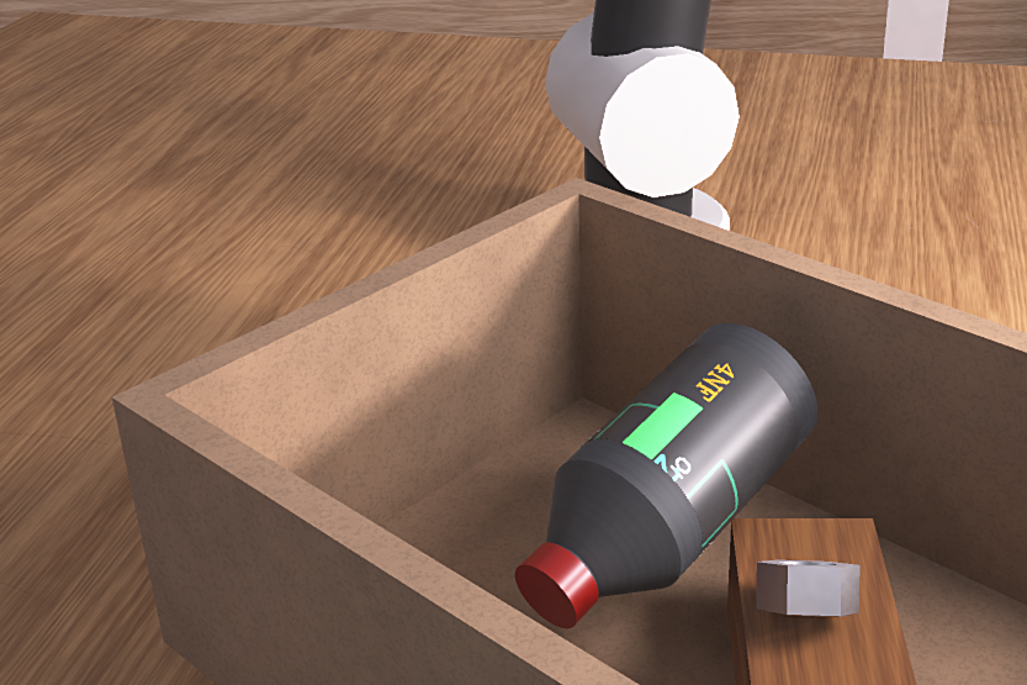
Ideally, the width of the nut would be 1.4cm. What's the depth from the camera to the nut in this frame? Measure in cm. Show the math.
True span ≈ 1.9 cm
Edges: (807, 614), (808, 560)
Span in pixels = √((808 − 807)² + (614 − 560)²) = 54 px
Focal length ≈ 1370 px
Depth = focal length × true span / span in pixels = 1370 × 1.9 / 54 = 48.2 cm
